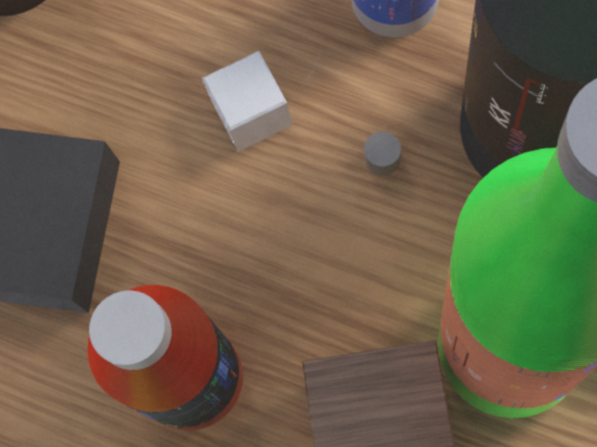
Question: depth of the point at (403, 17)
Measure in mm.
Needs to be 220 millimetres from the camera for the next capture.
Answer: 590 millimetres.

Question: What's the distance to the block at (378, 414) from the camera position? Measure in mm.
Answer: 488 millimetres.

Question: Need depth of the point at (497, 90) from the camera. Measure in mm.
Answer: 478 millimetres.

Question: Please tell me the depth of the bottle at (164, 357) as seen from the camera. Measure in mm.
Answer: 454 millimetres.

